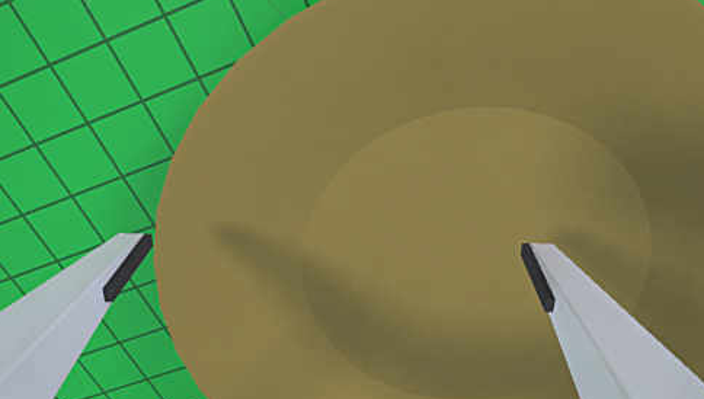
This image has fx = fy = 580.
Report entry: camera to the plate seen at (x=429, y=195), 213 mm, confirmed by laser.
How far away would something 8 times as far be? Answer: That comes to 1704 mm.
